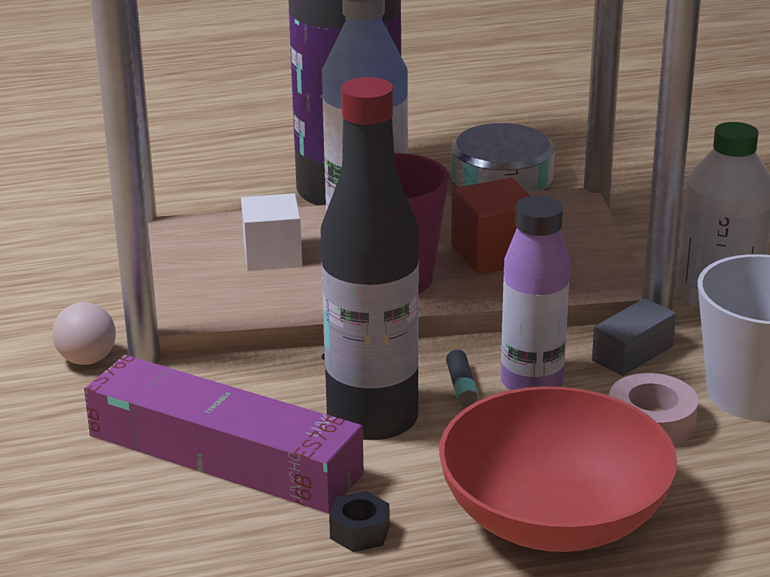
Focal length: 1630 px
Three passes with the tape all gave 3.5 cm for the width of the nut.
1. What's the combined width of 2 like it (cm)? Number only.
7
